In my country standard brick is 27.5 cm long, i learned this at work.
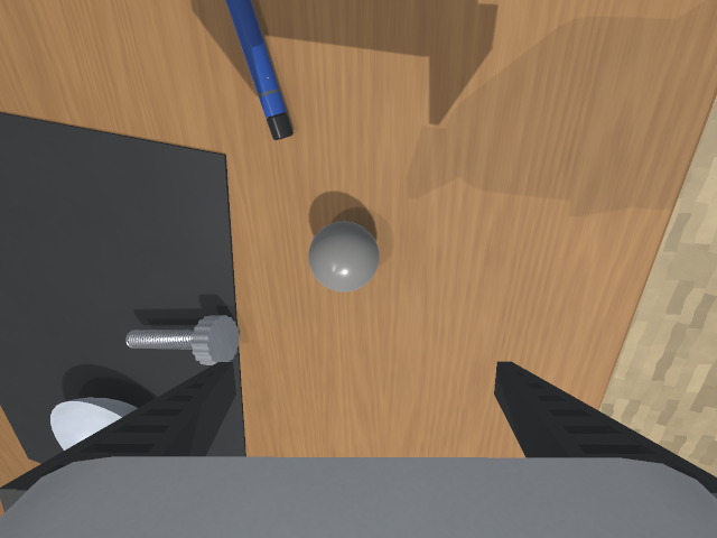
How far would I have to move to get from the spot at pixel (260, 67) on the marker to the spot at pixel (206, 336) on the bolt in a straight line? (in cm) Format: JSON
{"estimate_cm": 18.4}
